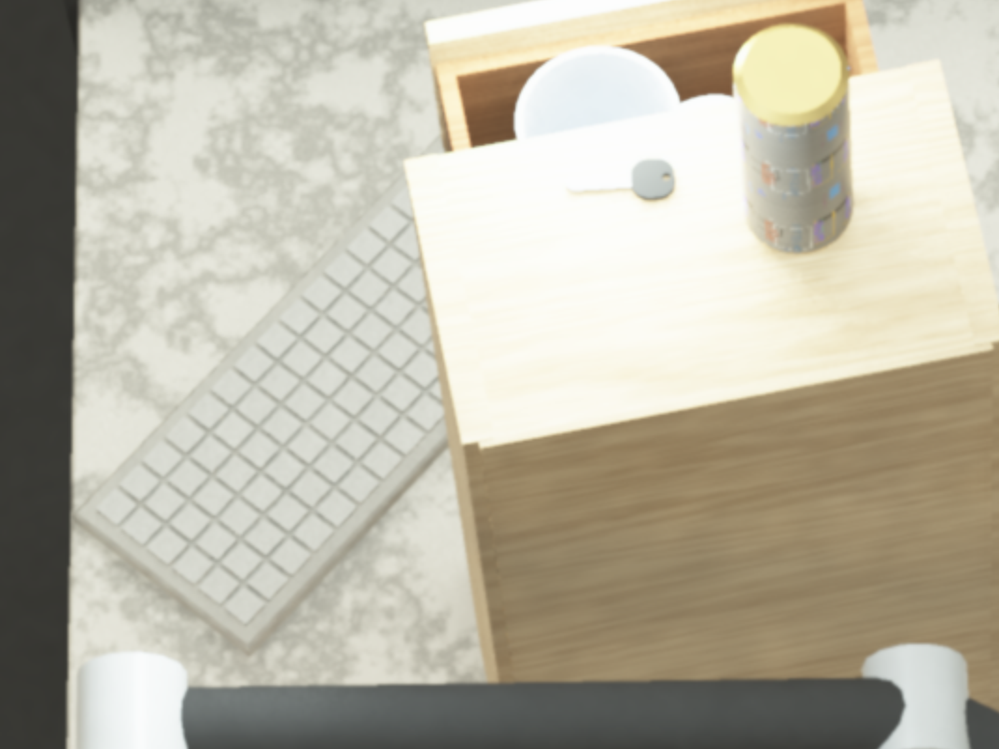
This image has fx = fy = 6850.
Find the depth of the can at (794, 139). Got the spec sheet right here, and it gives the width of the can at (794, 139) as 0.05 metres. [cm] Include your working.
Physical size ≈ 5.0 cm (given)
Endpoints: (738, 140), (850, 137)
Apparent size = sqrt((850 - 738)^2 + (140 - 137)^2) = 112 px
Distance from the camera = focal length * physical size / apparent size = 6850 * 5.0 / 112 = 305.8 cm
